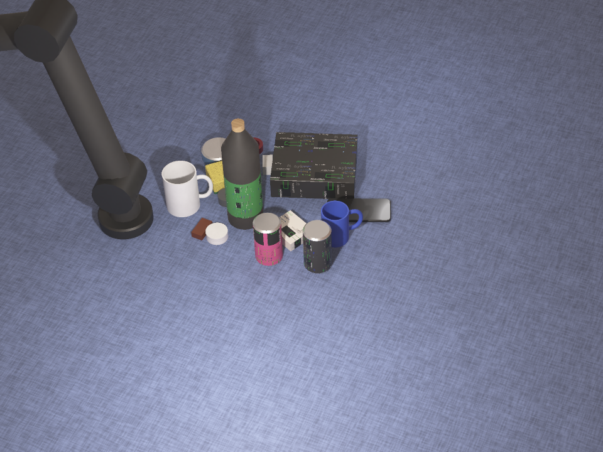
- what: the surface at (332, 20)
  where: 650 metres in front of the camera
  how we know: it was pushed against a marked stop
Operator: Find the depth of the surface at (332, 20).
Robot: That 650 metres doesn't fit this picture. I'd estimate 3.65 metres.
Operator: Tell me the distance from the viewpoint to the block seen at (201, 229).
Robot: 3.08 metres
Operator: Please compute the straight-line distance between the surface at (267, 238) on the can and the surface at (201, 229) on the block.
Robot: 0.22 metres
